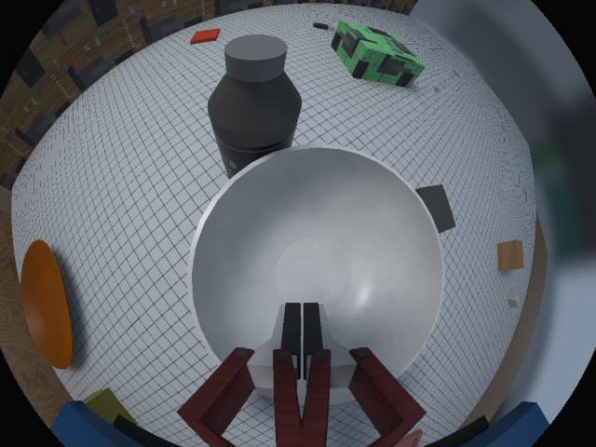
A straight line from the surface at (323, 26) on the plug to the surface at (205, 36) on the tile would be 24 cm long.
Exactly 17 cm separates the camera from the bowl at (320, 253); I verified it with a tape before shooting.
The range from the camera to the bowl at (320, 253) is 17 cm.
